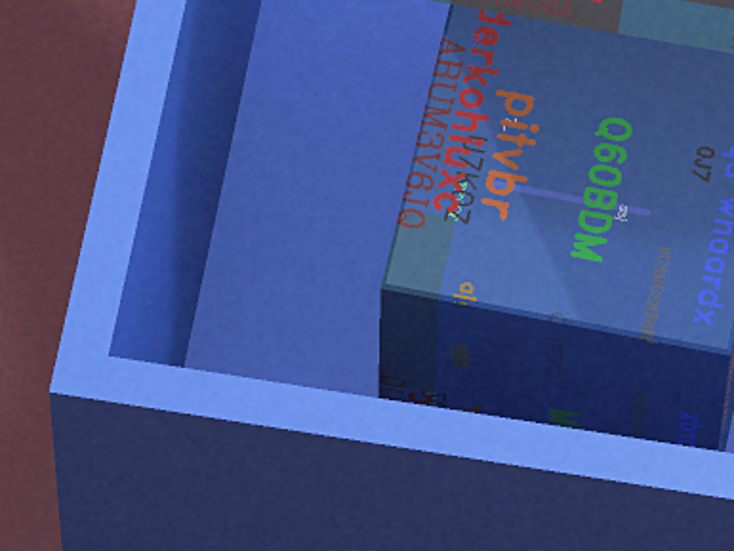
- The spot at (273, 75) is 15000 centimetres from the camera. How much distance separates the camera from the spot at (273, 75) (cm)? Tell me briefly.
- About 121 centimetres, going by the photo. Is 15000 centimetres a typo?
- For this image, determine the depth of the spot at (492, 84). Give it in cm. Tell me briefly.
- I'd estimate 112 centimetres.
